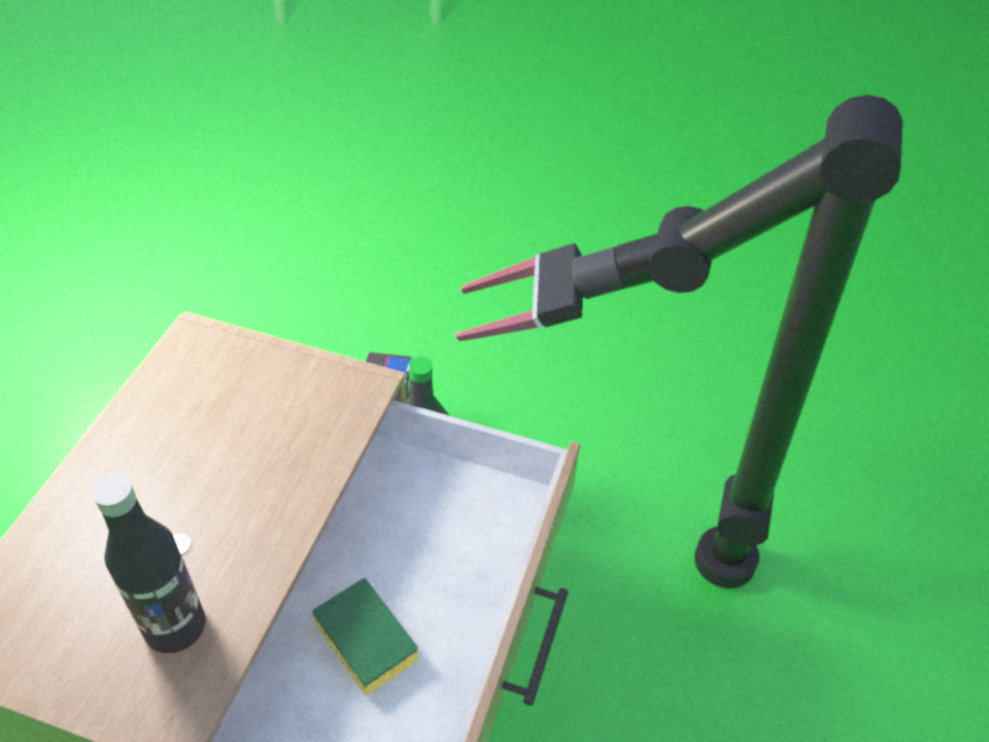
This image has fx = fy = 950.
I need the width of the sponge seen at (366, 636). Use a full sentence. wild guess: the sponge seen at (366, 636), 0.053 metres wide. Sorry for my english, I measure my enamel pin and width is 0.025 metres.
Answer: The true width of the sponge seen at (366, 636) is 0.07 metres.
